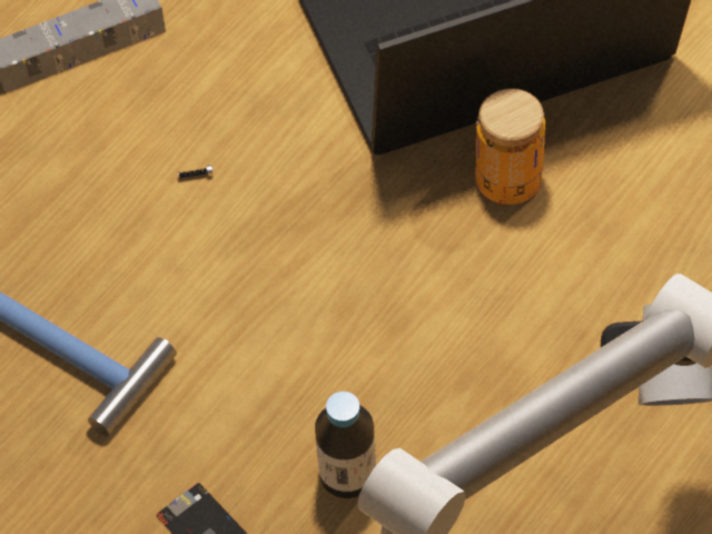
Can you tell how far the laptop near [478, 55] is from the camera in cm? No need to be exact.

232 cm

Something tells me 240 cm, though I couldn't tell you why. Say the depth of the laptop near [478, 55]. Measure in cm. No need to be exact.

232 cm

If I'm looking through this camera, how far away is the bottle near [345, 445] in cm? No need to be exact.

214 cm

